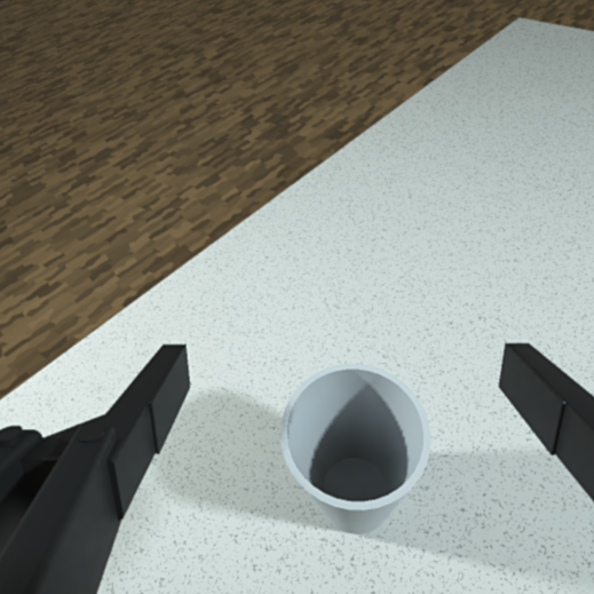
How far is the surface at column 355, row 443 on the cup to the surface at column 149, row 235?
Straight line: 139.7 cm.
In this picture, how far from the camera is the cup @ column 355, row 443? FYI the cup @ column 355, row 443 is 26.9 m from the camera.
That 26.9 m doesn't fit this picture. I'd estimate 26.9 cm.
